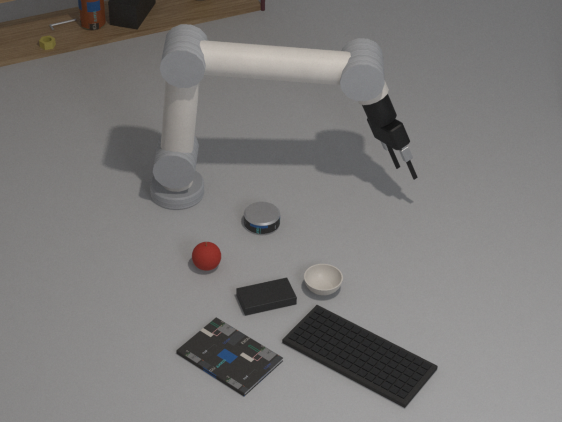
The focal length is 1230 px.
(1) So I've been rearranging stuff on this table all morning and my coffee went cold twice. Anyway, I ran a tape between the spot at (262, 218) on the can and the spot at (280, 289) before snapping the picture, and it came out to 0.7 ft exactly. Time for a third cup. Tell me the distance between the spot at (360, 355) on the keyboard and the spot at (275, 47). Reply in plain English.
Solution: Straight line: 2.2 ft.
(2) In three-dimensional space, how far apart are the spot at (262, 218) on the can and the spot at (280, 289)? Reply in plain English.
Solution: I get 0.7 ft.
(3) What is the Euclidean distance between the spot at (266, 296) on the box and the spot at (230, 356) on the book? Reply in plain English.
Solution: It comes to 0.6 ft.
